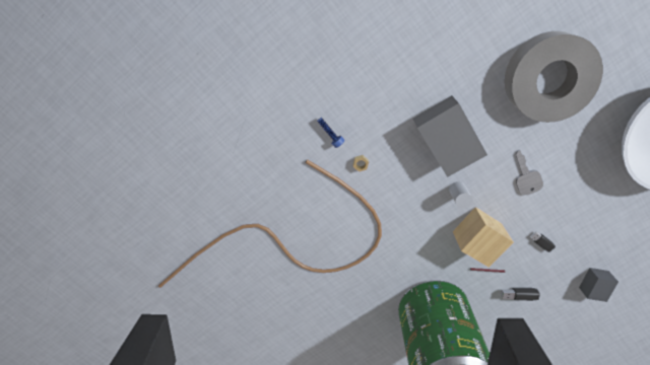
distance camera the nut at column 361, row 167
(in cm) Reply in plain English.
Somewhere near 42.8 cm.

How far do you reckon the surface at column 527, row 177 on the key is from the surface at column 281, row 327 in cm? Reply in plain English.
Close to 29.8 cm.

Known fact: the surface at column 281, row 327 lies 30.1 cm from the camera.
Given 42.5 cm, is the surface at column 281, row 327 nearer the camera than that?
Yep

